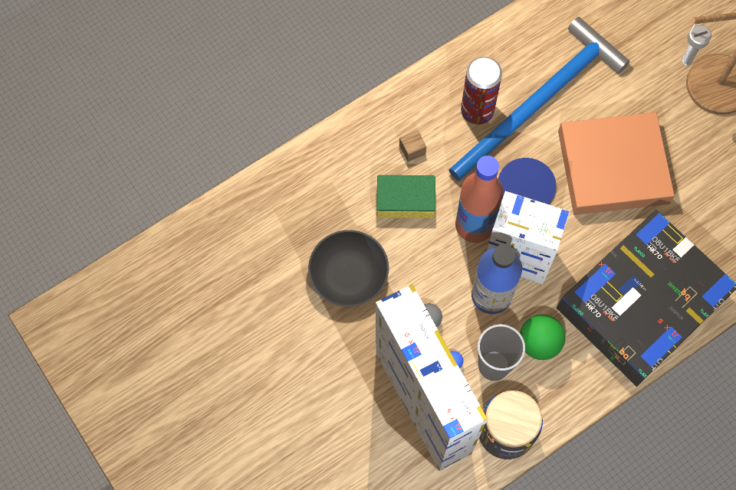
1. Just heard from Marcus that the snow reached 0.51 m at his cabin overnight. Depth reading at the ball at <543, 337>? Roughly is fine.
1.7 m
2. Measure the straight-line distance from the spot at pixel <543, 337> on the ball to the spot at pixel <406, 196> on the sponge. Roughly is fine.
0.3 m
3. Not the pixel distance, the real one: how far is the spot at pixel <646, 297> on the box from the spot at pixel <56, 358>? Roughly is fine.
0.9 m
